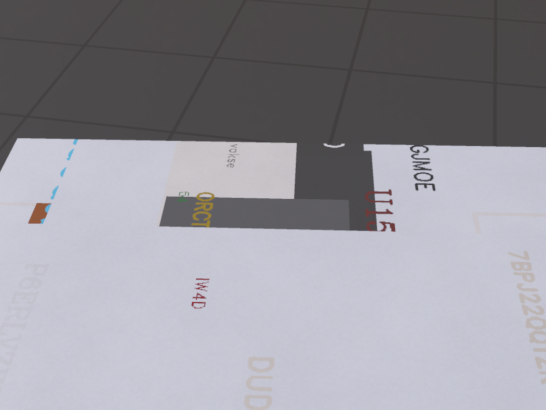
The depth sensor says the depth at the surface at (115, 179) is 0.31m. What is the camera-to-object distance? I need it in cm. 31 cm
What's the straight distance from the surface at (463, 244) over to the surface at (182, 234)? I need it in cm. 9.5 cm
